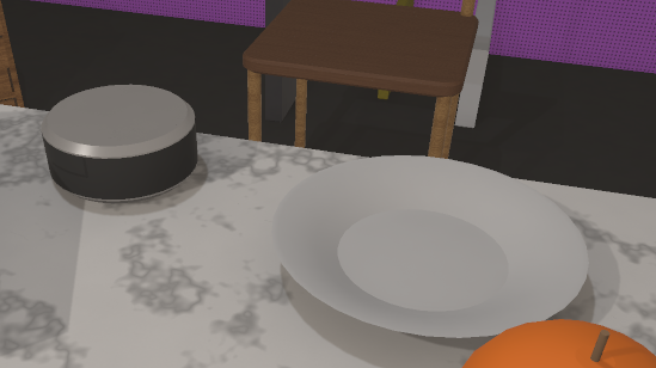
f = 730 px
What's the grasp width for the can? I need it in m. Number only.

0.08

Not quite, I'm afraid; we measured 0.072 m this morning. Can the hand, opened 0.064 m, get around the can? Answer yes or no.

No.

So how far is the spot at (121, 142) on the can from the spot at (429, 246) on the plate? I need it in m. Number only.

0.15

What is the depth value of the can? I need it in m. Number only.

0.341

